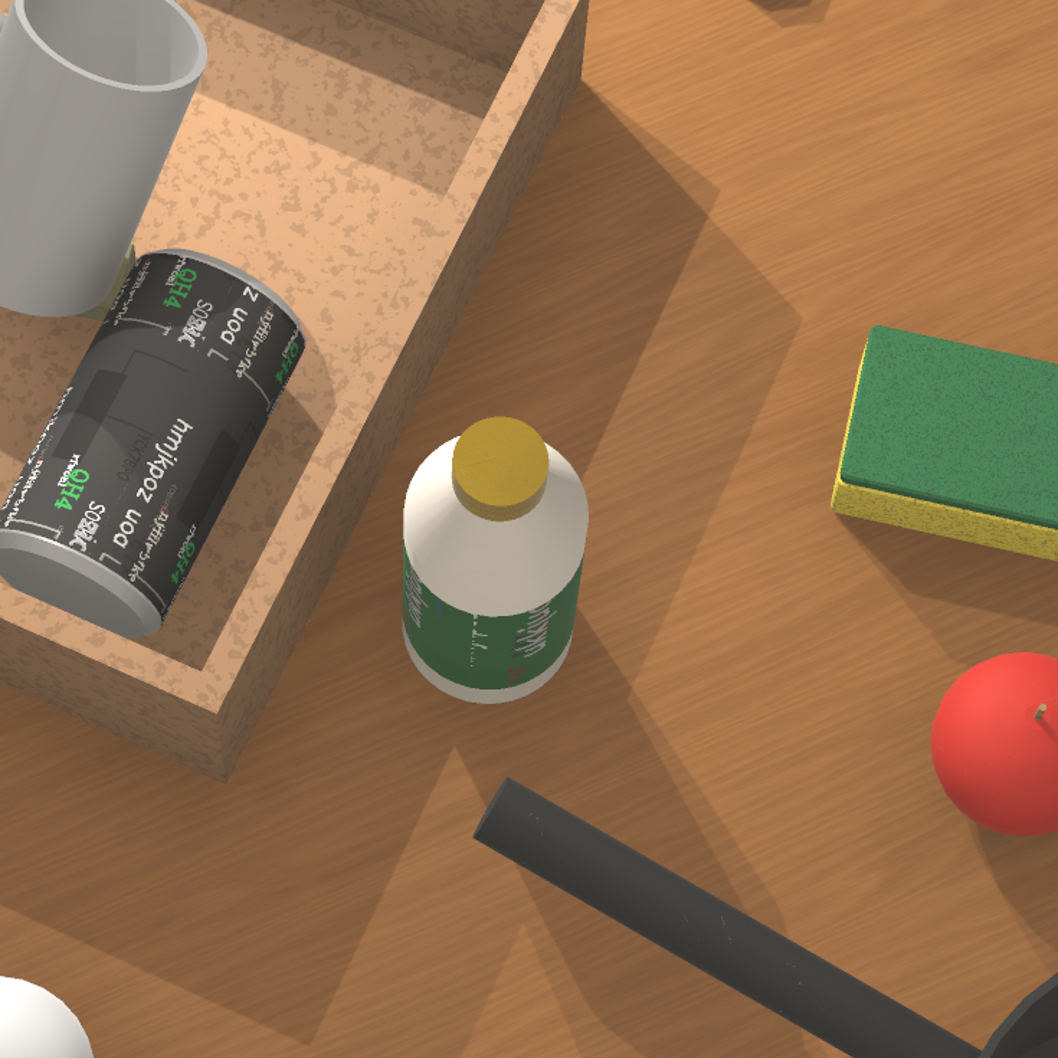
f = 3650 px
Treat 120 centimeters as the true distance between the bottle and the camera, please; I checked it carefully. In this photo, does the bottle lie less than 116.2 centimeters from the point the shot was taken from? No
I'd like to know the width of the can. Approximately 6.7 centimeters
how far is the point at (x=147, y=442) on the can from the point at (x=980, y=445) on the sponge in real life Approximately 29.8 centimeters
